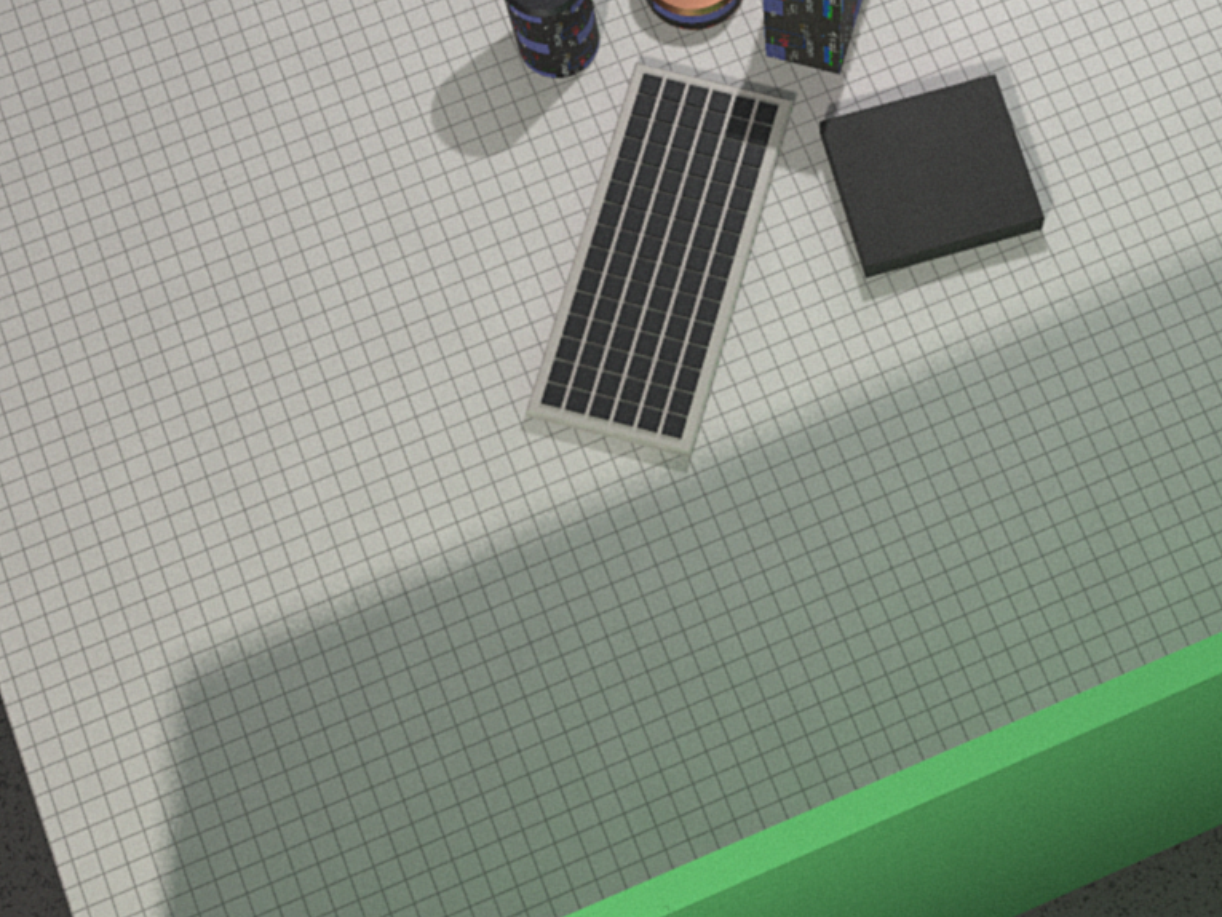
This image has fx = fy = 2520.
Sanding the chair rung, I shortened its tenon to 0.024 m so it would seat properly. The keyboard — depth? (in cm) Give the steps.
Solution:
Physical size ≈ 30.0 cm
Edges: (608, 436), (711, 80)
Size in pixels = √((711 - 608)² + (436 - 80)²) = 371 px
Distance = focal length · physical size / size in pixels = 2520 · 30.0 / 371 = 203.8 cm
